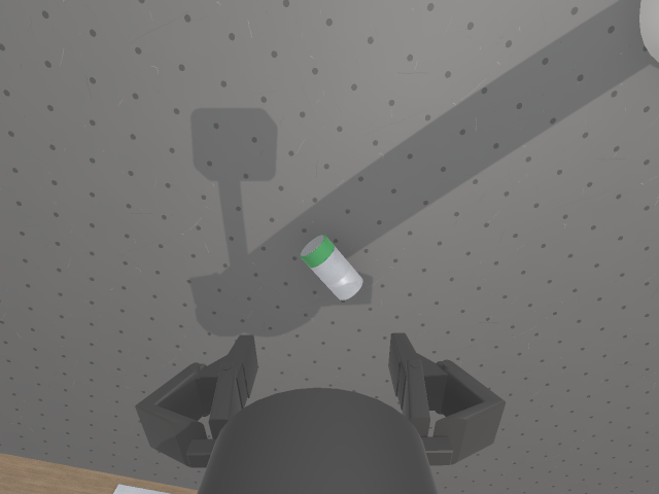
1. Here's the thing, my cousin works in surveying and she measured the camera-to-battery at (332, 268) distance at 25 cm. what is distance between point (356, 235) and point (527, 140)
~16 cm
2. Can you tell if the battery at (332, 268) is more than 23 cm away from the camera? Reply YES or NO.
YES
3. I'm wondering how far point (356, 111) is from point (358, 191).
~6 cm
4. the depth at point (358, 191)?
~25 cm
